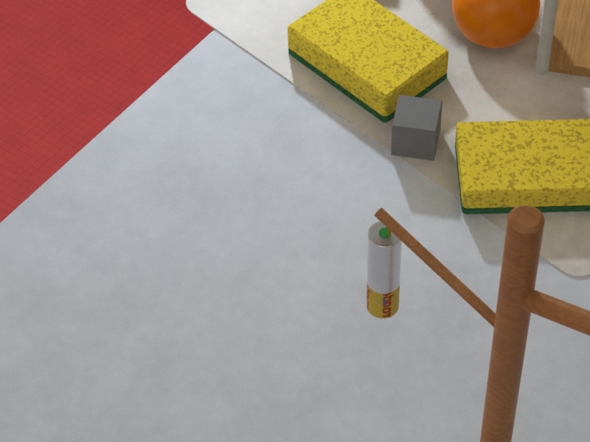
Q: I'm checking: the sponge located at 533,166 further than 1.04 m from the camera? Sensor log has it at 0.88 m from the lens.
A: nope
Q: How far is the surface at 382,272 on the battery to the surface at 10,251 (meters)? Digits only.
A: 0.305
